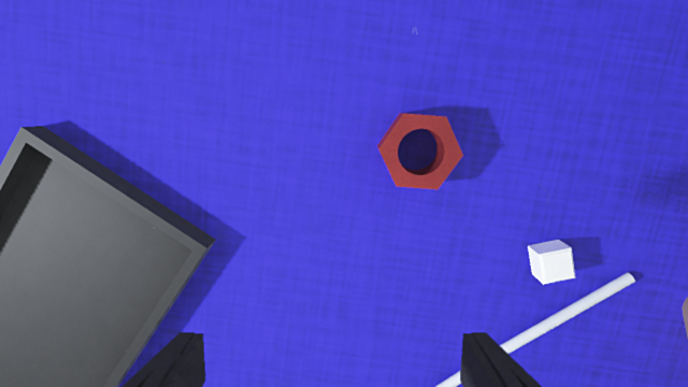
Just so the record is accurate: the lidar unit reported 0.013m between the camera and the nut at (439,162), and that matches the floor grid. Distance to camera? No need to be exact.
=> Roughly 0.23m. The 0.013m figure must have the wrong number or unit.
